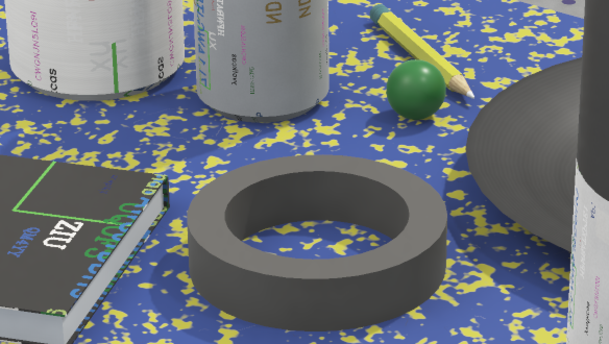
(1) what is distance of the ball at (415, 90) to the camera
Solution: 99.8 cm.
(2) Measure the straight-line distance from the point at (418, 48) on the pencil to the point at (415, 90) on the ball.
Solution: 7.4 cm.
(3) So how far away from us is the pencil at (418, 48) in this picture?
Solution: 106.8 cm.
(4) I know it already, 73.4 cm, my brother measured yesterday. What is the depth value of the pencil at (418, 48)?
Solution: 73.4 cm.
